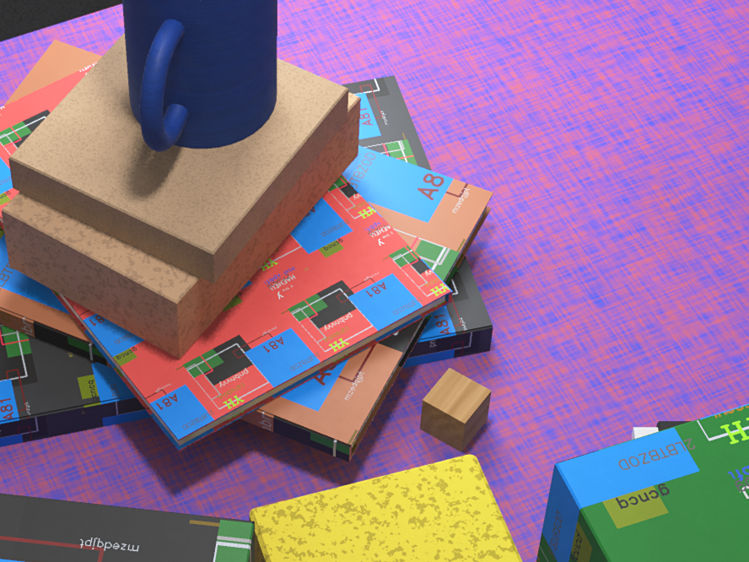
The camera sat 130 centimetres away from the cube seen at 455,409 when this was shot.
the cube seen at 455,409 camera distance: 130 centimetres
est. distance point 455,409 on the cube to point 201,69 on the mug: 26 centimetres
